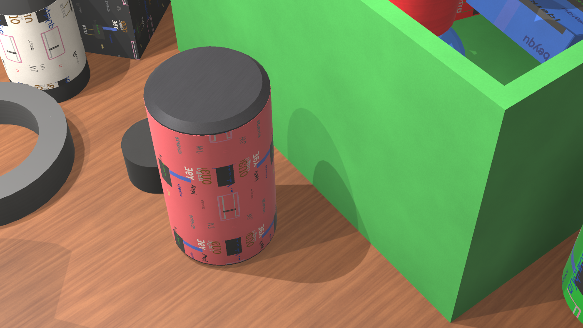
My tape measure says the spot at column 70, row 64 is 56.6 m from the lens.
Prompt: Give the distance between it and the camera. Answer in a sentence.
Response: I think there's been a mix-up: it looks like 56.6 centimetres, not 56.6 m.

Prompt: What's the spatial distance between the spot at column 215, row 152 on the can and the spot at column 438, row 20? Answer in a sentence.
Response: They're about 14.9 centimetres apart.

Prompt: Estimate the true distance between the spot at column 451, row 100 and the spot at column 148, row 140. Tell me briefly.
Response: Close to 23 centimetres.

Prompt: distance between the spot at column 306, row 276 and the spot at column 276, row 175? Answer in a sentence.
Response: It's about 8.2 centimetres.

